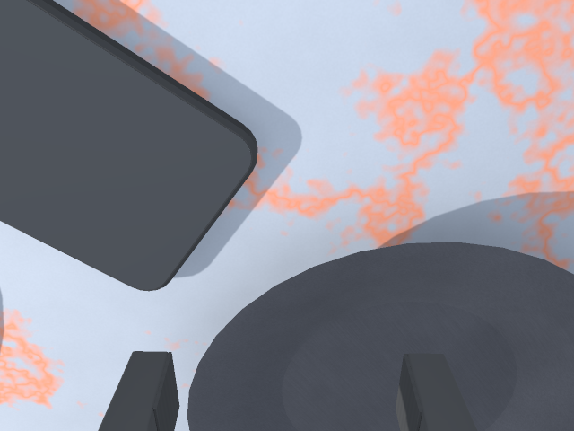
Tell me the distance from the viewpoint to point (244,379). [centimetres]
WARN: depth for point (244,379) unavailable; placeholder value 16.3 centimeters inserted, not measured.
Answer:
About 21.5 centimeters
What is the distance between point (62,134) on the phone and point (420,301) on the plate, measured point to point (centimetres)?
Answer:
About 14.4 centimeters
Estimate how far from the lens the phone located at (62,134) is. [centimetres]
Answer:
About 16.3 centimeters
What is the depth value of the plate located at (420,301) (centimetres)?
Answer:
About 20.6 centimeters
